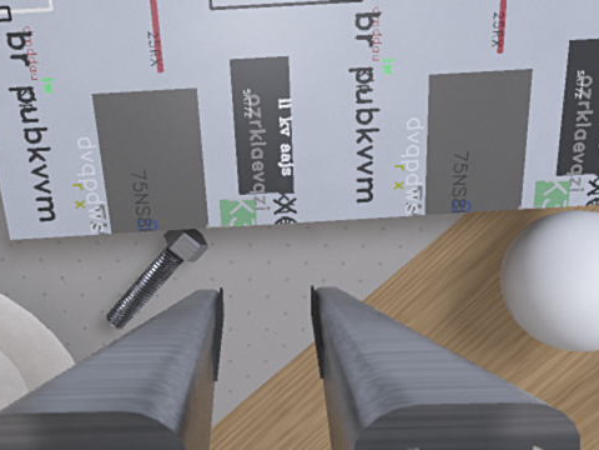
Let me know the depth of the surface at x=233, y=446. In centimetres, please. 31cm
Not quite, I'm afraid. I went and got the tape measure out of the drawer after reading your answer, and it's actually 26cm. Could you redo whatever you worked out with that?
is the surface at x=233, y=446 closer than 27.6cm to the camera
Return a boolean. true
